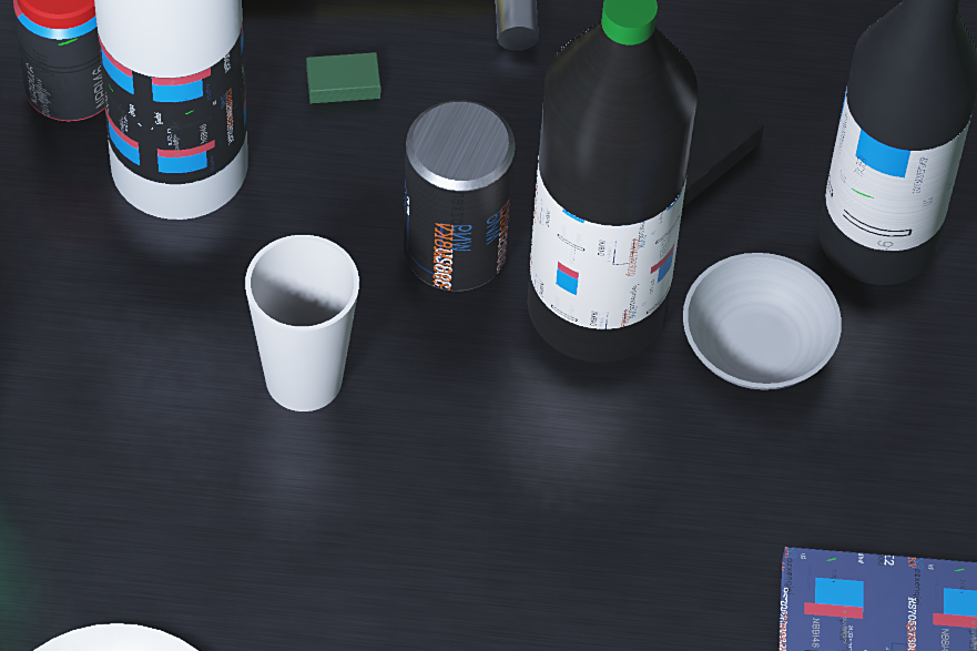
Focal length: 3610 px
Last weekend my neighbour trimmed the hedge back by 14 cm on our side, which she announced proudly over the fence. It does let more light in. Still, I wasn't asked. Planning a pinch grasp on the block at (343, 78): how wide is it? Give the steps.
Distance from the camera ≈ 233.8 cm
Endpoints: (341, 54), (345, 100)
Span in pixels = √((345 − 341)² + (100 − 54)²) = 46 px
True span = distance from the camera × span in pixels / focal length = 233.8 × 46 / 3610 = 3.0 cm
